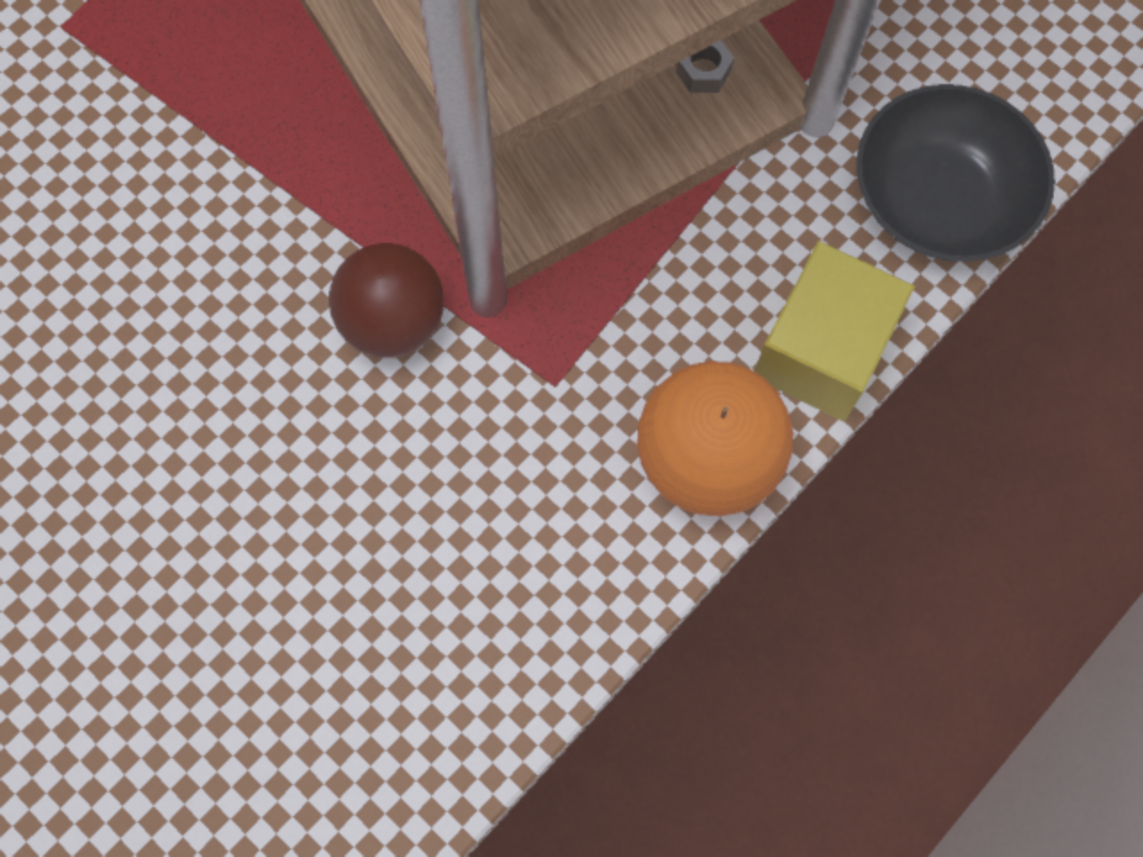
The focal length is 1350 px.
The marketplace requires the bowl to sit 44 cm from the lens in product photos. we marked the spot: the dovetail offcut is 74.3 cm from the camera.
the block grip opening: 5.1 cm
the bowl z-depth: 72 cm
